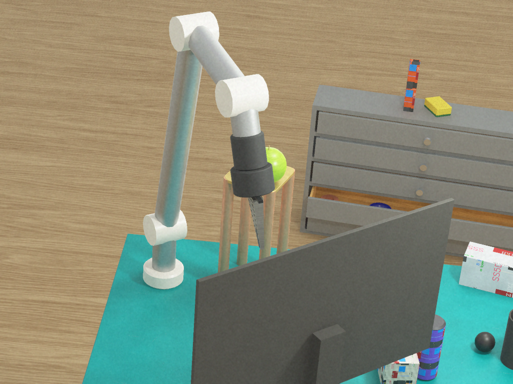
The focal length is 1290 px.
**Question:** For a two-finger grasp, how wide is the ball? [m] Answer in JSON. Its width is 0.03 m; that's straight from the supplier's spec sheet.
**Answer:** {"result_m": 0.03}

